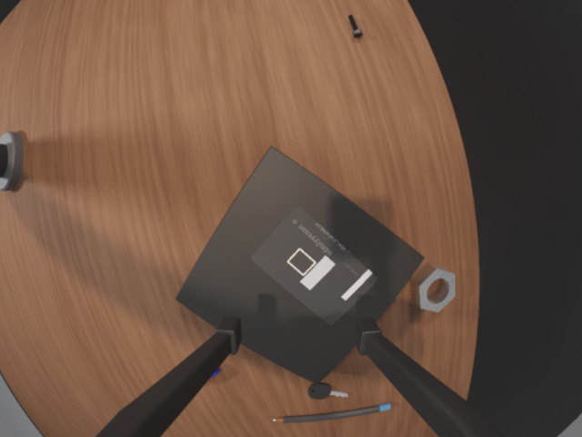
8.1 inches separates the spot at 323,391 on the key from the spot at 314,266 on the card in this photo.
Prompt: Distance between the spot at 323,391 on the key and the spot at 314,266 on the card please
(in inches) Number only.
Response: 8.1

